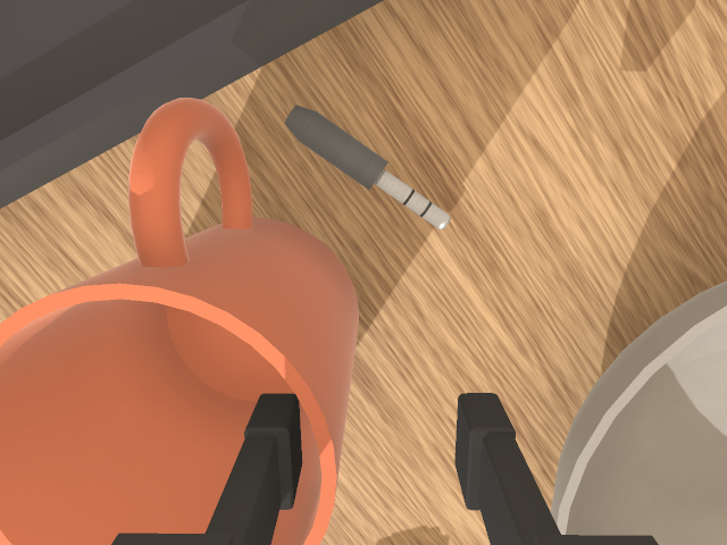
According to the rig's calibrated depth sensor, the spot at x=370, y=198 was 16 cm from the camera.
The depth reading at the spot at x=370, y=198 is 16 cm.
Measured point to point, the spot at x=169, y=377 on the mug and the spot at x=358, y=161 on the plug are 9.7 cm apart.
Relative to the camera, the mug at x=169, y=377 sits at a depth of 16.1 cm.
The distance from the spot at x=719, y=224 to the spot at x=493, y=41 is 9.8 cm.
